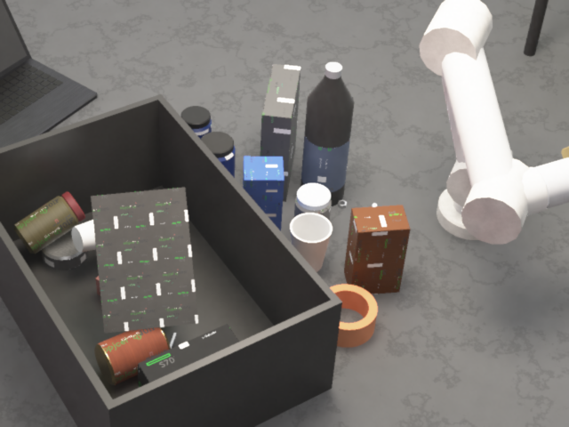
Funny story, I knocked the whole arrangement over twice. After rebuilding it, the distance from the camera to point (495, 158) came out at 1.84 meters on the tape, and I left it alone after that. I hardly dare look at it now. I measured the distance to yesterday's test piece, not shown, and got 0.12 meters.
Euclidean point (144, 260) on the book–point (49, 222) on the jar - 0.25 meters.
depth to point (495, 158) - 1.84 meters.
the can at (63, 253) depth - 2.02 meters.
